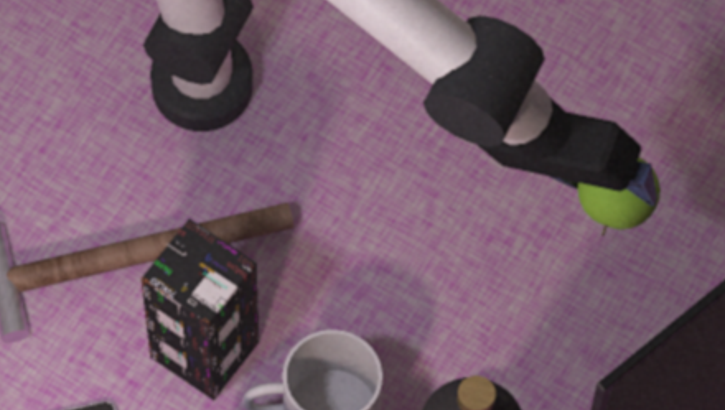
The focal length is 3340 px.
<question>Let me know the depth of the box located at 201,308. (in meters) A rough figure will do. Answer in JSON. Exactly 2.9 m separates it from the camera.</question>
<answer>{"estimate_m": 2.9}</answer>
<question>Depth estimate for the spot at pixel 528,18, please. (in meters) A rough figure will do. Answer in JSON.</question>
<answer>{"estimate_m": 3.2}</answer>
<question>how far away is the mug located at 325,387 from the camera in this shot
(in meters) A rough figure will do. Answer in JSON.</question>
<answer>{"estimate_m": 3.1}</answer>
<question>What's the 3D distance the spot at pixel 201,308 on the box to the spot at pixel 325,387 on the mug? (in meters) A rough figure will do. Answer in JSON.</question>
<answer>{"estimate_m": 0.2}</answer>
